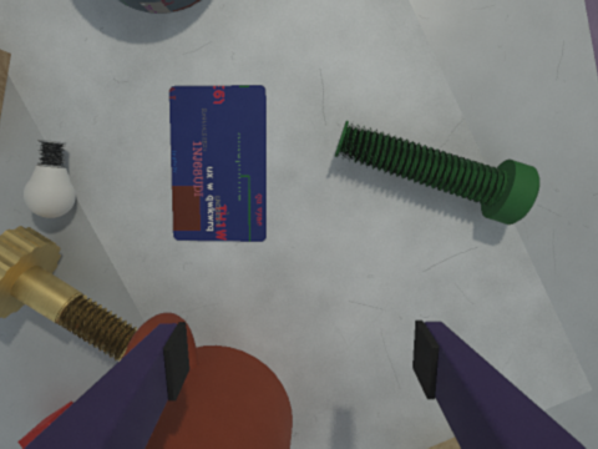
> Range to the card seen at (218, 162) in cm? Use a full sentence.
The card seen at (218, 162) is at a depth of 22.7 centimeters.
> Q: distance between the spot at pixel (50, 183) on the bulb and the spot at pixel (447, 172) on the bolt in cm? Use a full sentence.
The Euclidean distance from the spot at pixel (50, 183) on the bulb to the spot at pixel (447, 172) on the bolt measures 20.3 centimeters.
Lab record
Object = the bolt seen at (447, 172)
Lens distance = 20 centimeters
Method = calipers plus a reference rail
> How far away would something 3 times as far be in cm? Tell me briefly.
That comes to 60 centimeters.
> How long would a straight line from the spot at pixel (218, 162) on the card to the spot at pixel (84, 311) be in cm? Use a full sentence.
Measured point to point, the spot at pixel (218, 162) on the card and the spot at pixel (84, 311) are 10.5 centimeters apart.
